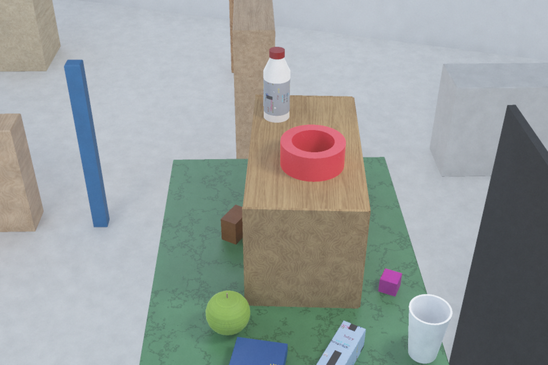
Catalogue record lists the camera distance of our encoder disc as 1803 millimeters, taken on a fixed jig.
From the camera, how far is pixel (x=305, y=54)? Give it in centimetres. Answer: around 427.2 cm
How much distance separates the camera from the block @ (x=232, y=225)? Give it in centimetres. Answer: around 134.8 cm
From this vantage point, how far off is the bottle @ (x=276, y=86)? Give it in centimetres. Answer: around 129.7 cm
